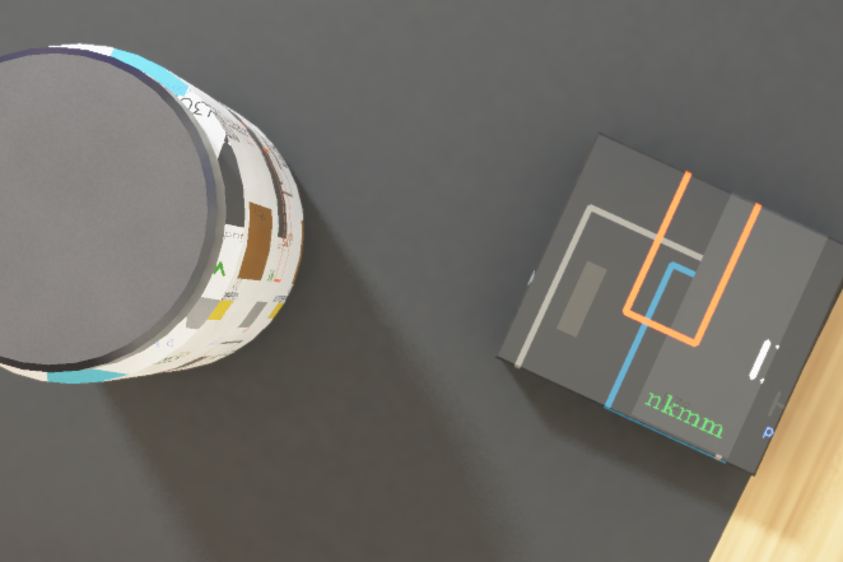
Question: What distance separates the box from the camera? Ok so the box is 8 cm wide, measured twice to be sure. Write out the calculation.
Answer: True size = 8.0 cm, as given
Opposite edges: (546, 244), (805, 362)
Size in the image = sqrt((805 - 546)^2 + (362 - 244)^2) = 285 px
Focal length: about 1650 px
Distance = focal length * true size / size in the image = 1650 * 8.0 / 285 = 46.3 cm
